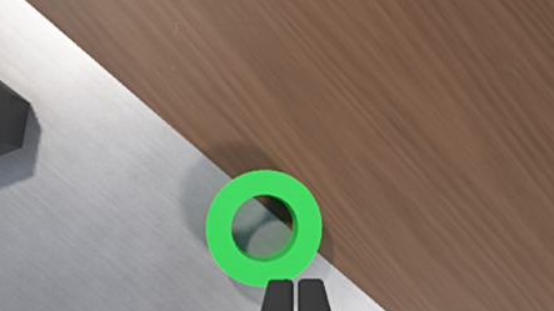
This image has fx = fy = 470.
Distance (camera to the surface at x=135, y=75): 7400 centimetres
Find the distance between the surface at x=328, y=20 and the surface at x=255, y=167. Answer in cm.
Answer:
9 centimetres
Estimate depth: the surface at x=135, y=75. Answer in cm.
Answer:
It looks closer to 24.1 centimetres, so I'd double-check that 7400 centimetres.
